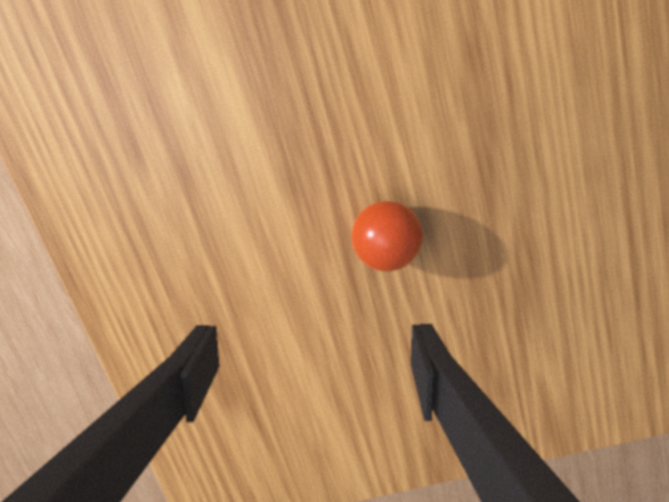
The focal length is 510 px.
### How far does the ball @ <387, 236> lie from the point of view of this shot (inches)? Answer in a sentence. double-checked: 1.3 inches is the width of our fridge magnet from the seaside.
The ball @ <387, 236> sits 10.4 inches from the camera.

